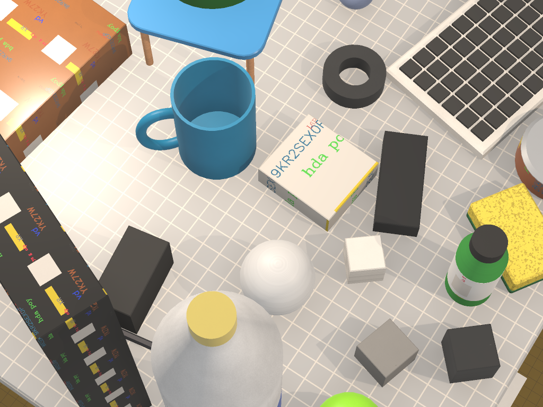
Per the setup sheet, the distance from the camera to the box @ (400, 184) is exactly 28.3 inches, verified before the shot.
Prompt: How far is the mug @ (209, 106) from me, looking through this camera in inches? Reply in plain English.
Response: It's 29.5 inches away.

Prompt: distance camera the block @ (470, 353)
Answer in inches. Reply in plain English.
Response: 25.9 inches from the camera.

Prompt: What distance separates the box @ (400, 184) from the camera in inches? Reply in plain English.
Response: The answer is 28.3 inches.

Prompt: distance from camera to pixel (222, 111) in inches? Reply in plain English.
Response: Depth: 29.7 inches.

